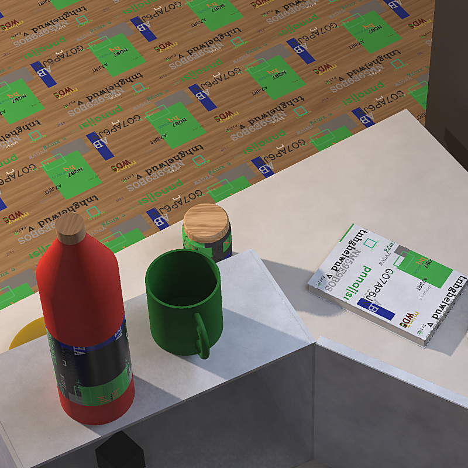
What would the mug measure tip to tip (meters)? 0.13 metres
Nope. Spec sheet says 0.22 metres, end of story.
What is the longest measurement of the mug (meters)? 0.22 metres
